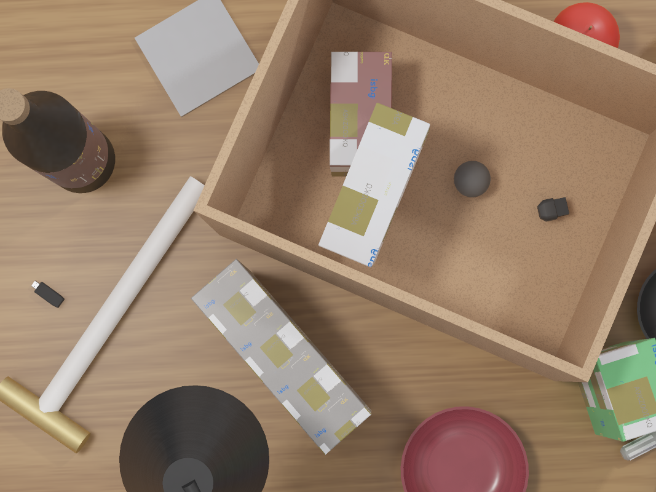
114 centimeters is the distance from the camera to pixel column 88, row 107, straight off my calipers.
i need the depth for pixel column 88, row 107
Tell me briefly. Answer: The depth is 114 centimeters.
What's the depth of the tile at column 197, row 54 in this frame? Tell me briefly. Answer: The camera is 114 centimeters from the tile at column 197, row 54.
